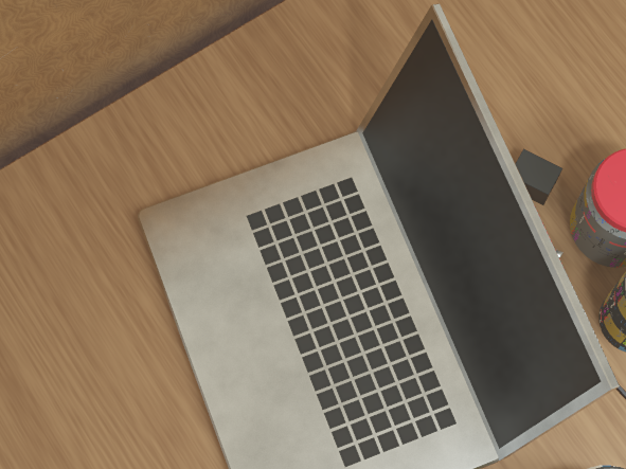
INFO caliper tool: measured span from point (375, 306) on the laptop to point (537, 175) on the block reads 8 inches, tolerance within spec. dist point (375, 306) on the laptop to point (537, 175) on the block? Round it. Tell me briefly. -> Based on your figure, 8 inches.
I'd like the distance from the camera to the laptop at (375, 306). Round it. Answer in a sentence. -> That's 46 inches.
